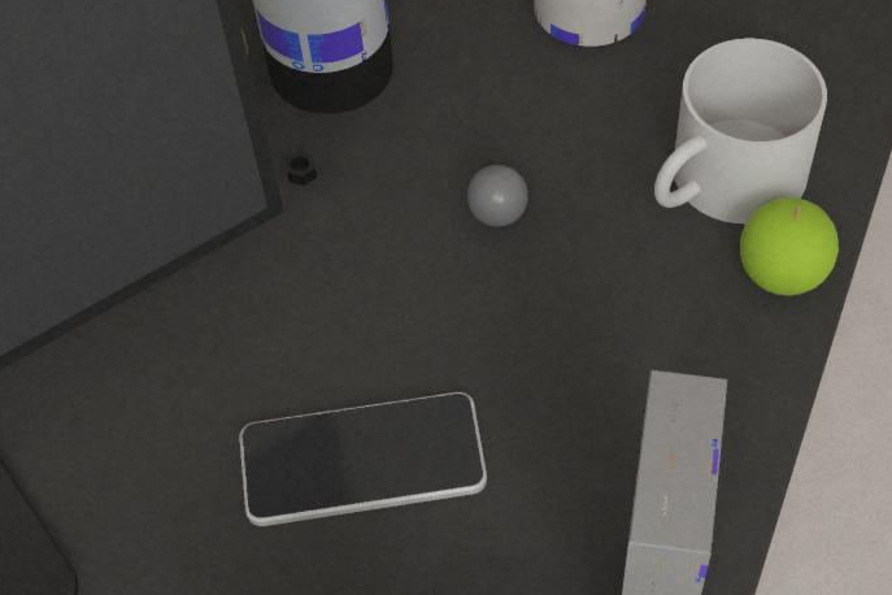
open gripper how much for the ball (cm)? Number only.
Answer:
3.8
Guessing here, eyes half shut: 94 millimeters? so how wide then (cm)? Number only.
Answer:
3.8
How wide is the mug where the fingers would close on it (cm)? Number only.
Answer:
8.9
